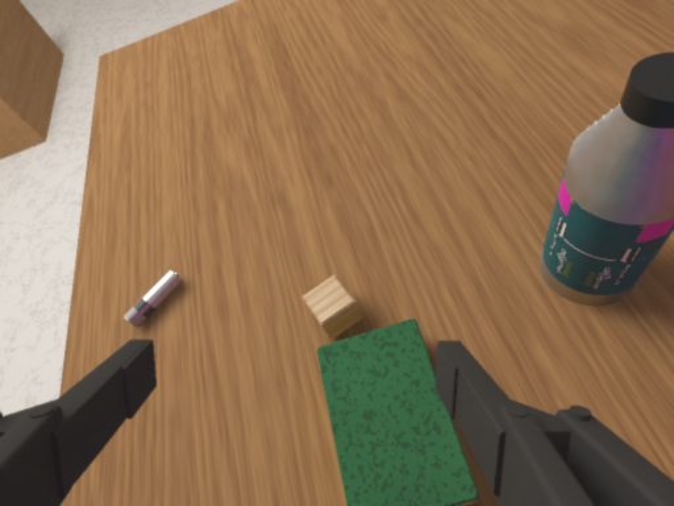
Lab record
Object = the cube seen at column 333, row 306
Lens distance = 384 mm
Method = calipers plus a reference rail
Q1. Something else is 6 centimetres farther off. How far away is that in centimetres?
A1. It works out to 44.4 centimetres.

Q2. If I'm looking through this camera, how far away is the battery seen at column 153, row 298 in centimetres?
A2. The depth is 46.4 centimetres.

